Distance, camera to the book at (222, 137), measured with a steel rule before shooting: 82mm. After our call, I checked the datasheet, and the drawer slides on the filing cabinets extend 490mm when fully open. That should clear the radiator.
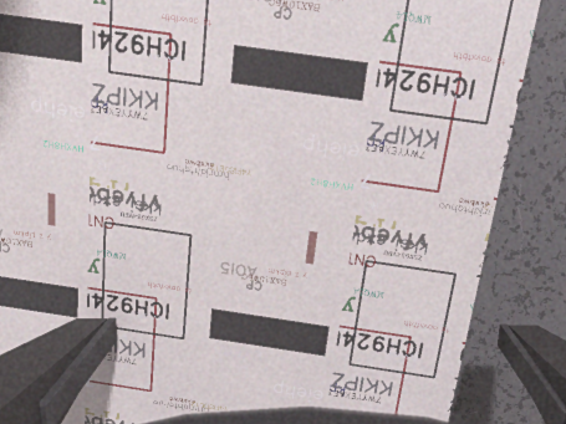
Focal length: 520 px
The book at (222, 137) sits 82mm from the camera.
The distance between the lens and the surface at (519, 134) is 88mm.
